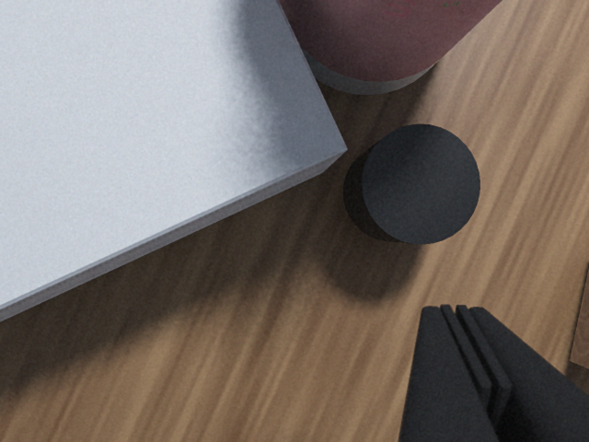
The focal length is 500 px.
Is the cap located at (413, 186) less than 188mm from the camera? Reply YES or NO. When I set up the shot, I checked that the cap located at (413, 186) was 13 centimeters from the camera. YES
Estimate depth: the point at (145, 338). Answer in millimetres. 155mm
